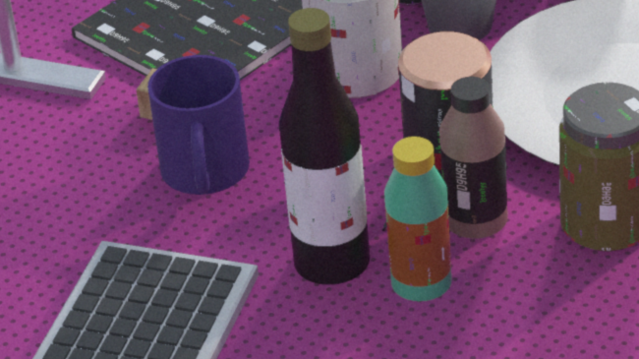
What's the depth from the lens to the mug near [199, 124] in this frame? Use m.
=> 1.89m.
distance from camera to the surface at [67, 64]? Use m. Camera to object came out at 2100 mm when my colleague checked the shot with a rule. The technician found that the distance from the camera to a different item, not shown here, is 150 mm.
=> 2.1m.
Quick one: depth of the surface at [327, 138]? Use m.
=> 1.76m.
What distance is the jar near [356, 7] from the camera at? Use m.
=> 1.96m.
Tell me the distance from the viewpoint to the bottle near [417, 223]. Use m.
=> 1.78m.
